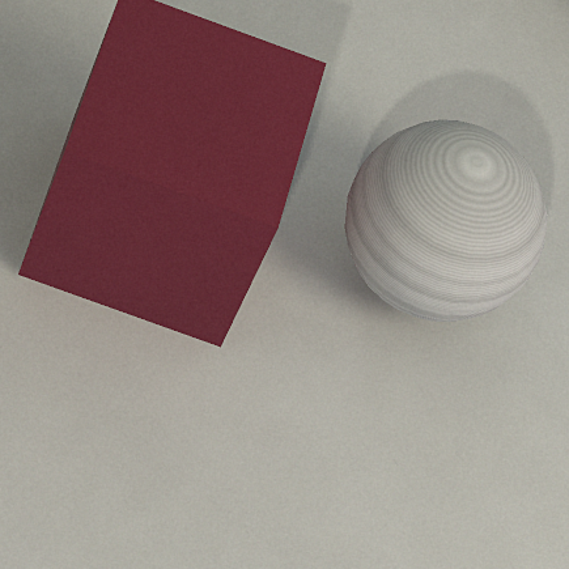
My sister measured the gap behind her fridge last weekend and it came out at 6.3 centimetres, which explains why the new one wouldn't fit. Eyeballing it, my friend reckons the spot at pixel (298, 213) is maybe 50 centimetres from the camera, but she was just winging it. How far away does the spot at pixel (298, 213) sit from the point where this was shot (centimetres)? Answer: Roughly 70.7 centimetres.
